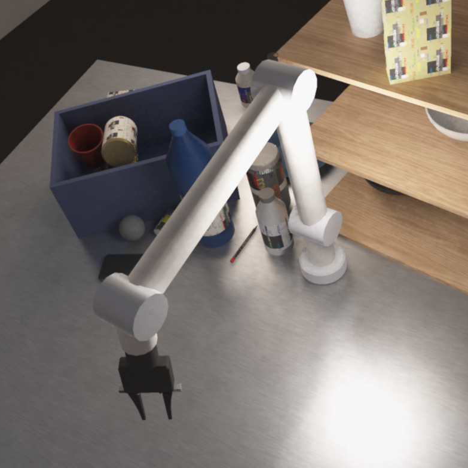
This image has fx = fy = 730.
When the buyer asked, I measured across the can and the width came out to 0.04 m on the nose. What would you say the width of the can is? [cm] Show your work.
True size ≈ 4.0 cm (your figure)
Answer: 4.0 cm
